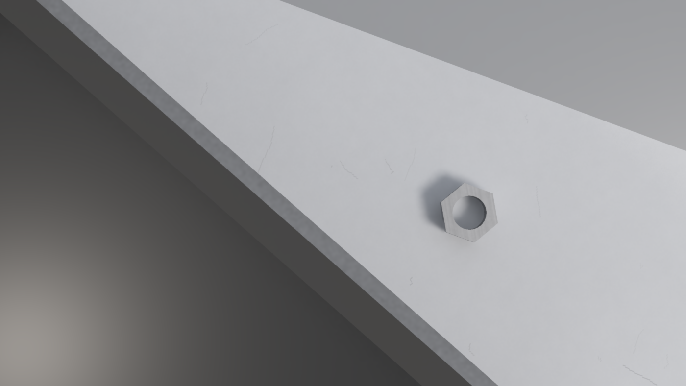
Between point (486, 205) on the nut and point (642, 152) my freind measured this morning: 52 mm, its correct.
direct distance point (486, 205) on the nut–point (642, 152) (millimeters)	52
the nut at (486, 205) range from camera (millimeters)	451
